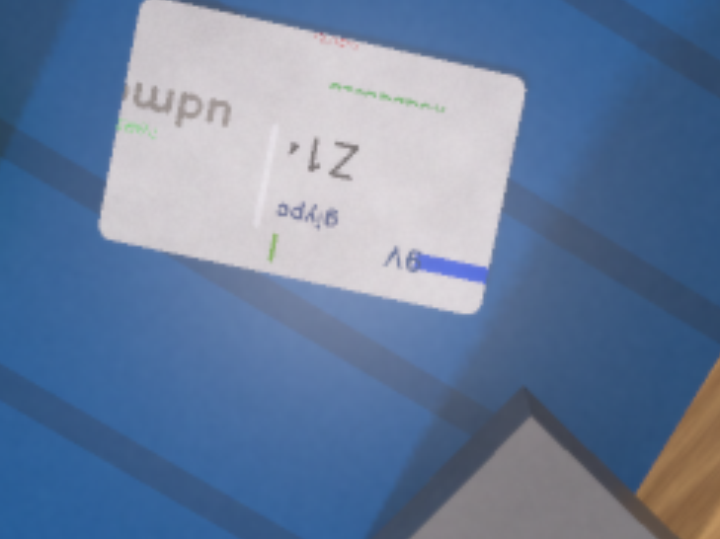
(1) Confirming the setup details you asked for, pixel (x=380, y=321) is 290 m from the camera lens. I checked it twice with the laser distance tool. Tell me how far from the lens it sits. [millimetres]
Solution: That 290 m doesn't fit this picture. I'd estimate 286 millimeters.
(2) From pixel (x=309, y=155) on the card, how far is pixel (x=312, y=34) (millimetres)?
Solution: 27 millimeters
